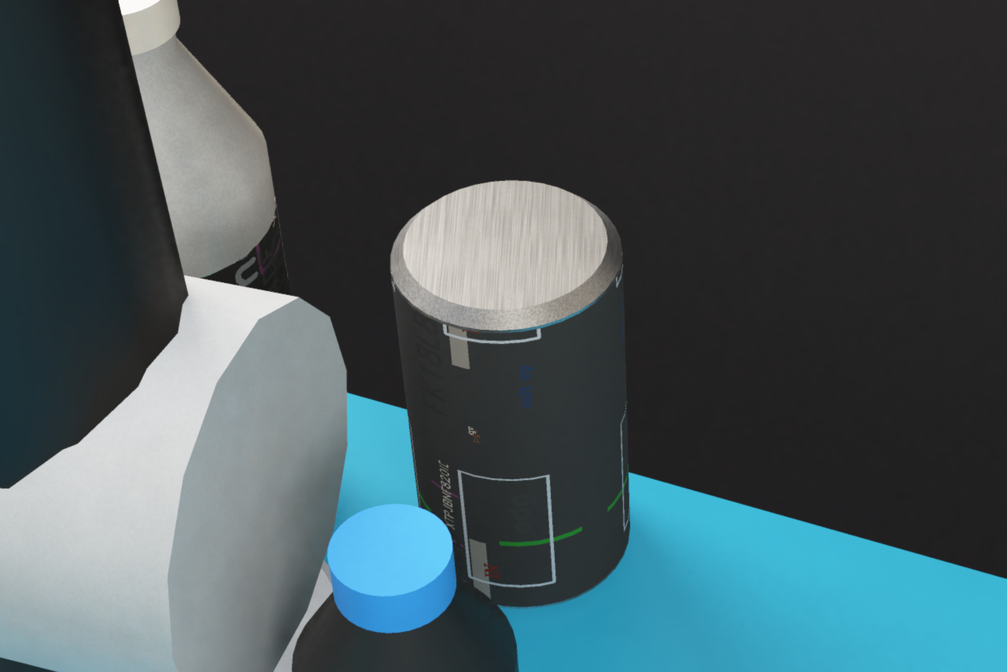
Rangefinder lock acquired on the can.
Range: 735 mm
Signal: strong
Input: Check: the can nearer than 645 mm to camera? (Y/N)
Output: N
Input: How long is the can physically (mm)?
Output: 160
